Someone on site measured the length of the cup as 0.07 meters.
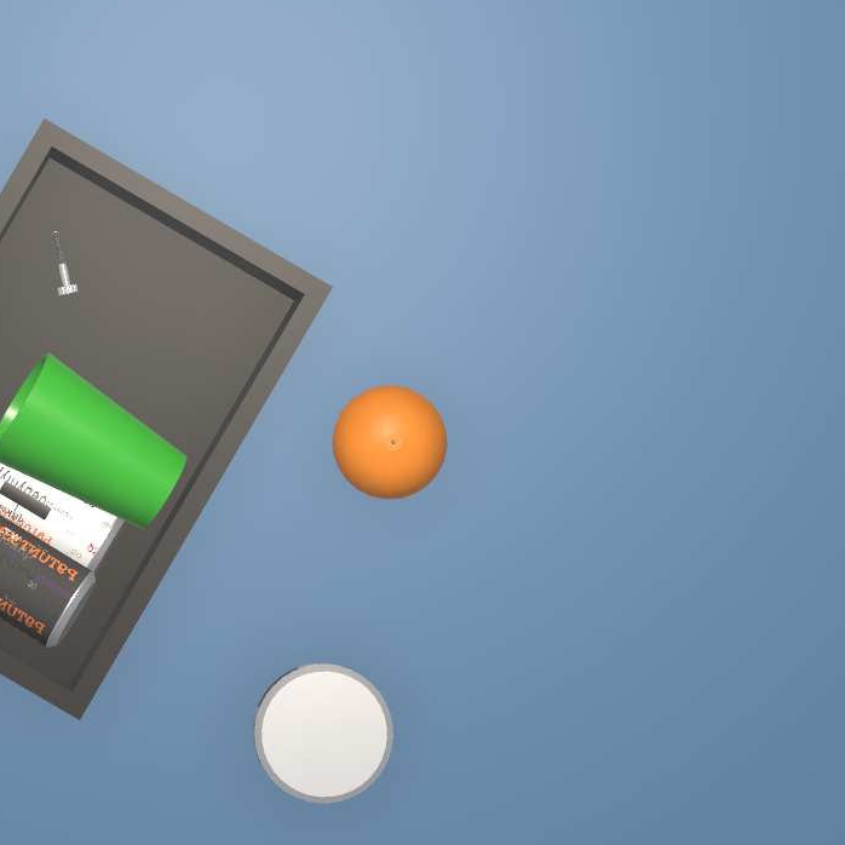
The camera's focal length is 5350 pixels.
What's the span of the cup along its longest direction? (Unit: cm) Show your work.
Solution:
Real size ≈ 7.0 cm, as given
There's nothing to calculate: the length is 7.0 cm.
